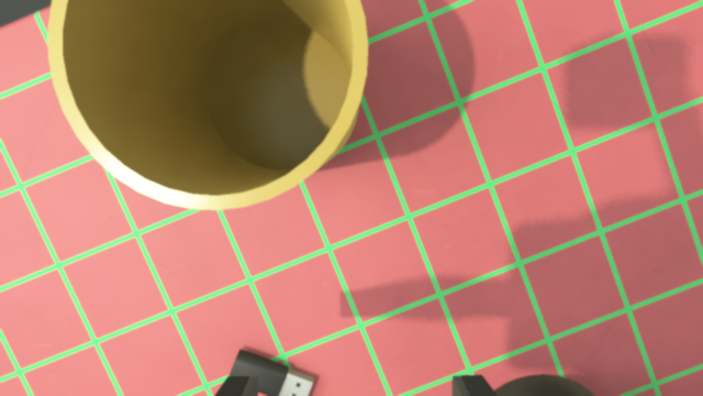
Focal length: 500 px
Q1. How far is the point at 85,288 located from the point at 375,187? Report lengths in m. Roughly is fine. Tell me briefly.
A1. Just about 0.13 m.

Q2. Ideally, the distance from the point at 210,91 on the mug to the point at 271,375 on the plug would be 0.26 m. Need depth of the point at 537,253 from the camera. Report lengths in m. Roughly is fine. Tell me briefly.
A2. Depth: 0.21 m.

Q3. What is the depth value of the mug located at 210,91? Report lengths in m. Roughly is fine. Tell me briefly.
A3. I'd estimate 0.2 m.

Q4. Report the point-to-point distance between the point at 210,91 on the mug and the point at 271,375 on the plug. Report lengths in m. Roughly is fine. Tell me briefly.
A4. I get 0.12 m.

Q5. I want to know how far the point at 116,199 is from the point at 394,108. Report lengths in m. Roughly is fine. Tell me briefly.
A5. Around 0.12 m, point to point.

